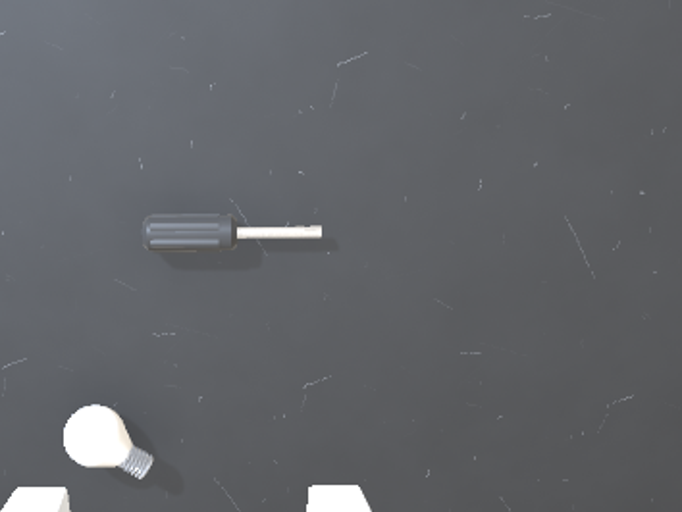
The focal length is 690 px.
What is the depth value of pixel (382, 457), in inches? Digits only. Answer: 18.1
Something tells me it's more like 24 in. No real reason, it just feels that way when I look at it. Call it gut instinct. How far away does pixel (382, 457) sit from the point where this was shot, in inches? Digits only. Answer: 18.1
